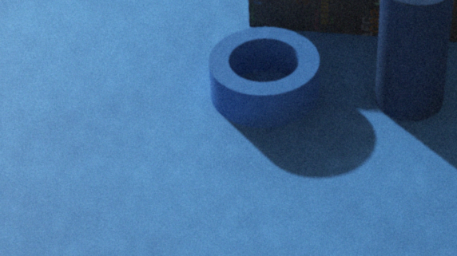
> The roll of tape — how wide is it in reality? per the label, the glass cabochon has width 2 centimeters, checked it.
4.8 centimeters
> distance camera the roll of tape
46.6 centimeters
